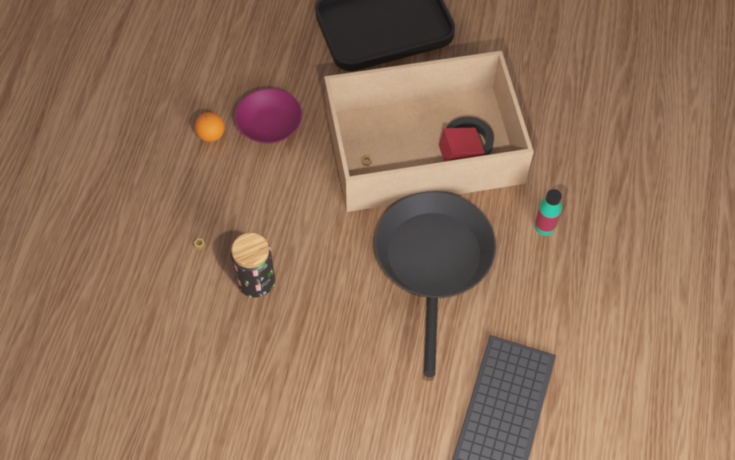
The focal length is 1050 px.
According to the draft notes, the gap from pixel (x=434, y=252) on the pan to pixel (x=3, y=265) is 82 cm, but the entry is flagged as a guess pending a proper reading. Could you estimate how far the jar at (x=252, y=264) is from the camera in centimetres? 194 cm.
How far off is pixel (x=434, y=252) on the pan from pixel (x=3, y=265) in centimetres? 86 cm.
